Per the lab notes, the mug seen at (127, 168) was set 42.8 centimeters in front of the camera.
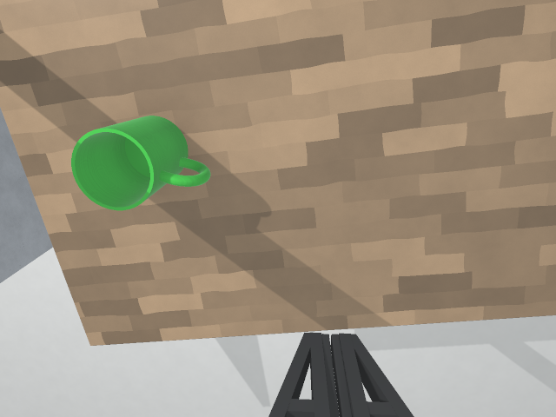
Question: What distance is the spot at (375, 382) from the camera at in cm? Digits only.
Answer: 9.5

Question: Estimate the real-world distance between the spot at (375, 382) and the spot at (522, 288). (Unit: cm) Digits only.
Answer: 46.8

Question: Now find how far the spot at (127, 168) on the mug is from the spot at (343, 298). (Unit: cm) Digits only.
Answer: 31.6

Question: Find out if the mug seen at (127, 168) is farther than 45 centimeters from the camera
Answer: nope

